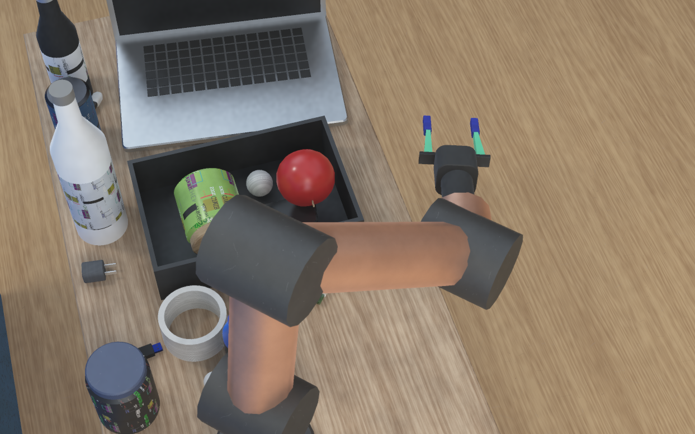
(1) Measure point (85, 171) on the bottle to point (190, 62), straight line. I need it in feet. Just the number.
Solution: 1.3
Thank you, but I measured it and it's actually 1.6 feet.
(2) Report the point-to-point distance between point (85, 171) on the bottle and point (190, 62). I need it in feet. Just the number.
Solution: 1.6
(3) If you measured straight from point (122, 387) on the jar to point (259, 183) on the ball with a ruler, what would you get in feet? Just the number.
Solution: 1.7
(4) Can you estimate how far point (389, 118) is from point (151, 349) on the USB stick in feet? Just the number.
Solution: 5.5
